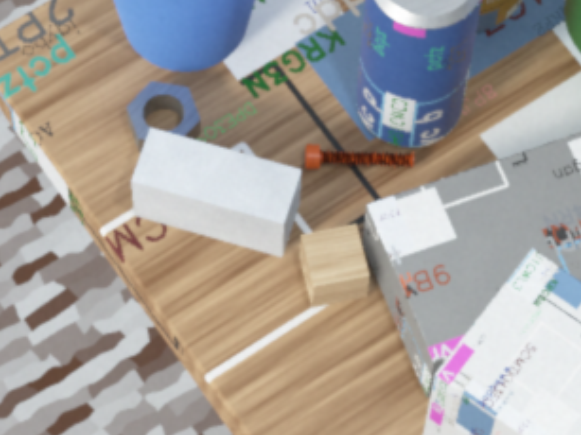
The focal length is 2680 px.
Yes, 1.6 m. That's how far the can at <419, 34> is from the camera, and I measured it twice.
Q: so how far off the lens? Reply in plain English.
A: 1.6 m, as you mentioned.
